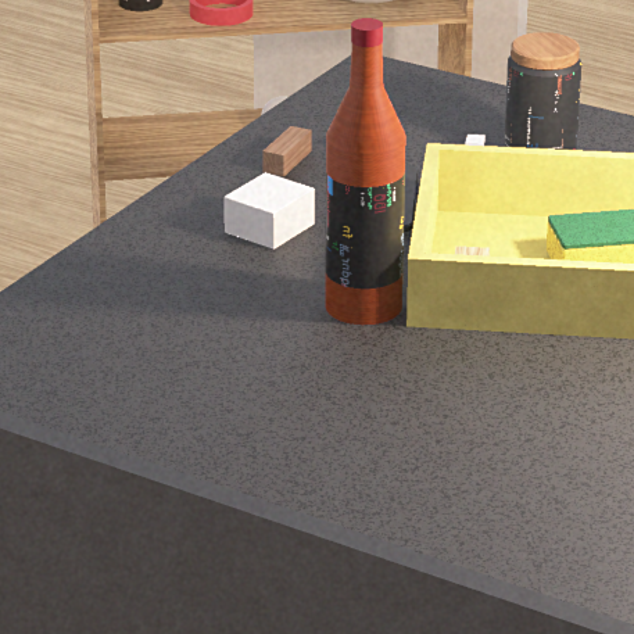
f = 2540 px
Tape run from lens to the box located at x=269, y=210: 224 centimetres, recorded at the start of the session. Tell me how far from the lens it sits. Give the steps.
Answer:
Depth = 224.0 cm, as given
No estimate is needed, so the answer is 224.0 cm.
